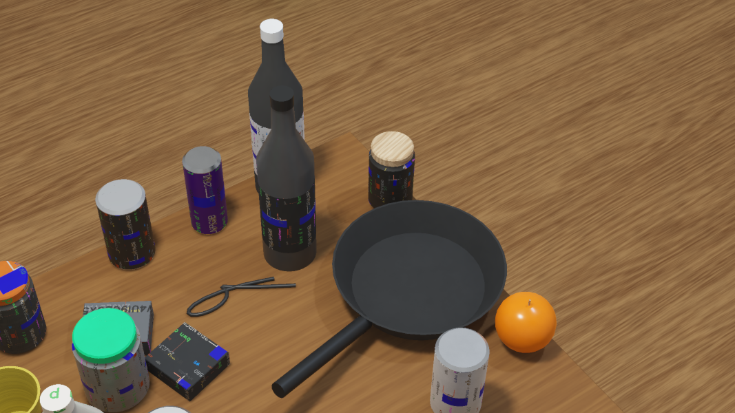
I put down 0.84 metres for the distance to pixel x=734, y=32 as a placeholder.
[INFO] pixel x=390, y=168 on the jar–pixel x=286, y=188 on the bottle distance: 0.19 metres.
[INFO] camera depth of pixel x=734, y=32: 3.5 metres.
